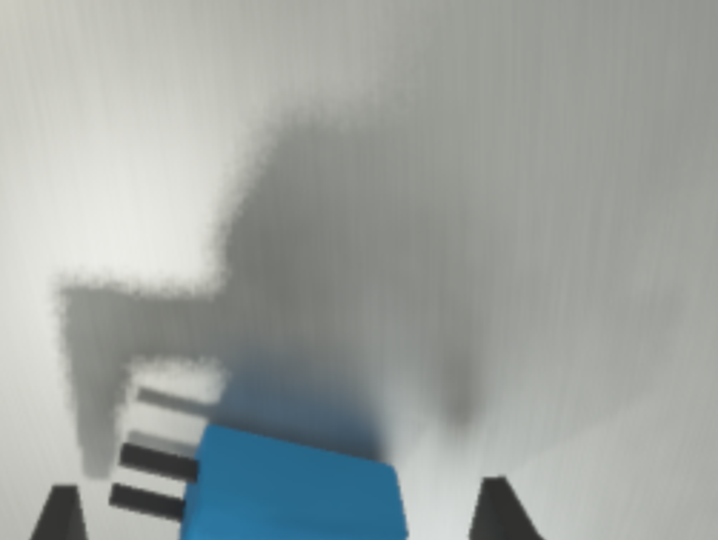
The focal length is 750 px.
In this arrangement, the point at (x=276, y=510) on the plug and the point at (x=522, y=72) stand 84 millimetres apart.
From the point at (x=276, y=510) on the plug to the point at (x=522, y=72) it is 84 millimetres.
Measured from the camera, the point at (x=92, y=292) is 126 millimetres away.
